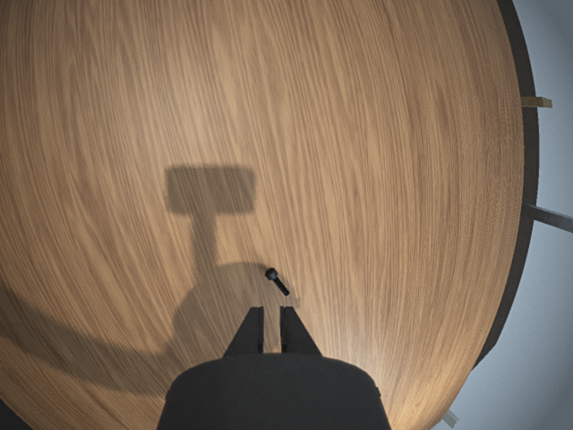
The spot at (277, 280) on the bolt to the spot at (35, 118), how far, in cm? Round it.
approximately 23 centimeters
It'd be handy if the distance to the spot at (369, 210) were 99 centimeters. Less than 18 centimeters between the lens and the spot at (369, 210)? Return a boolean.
false
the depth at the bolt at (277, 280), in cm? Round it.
approximately 19 centimeters
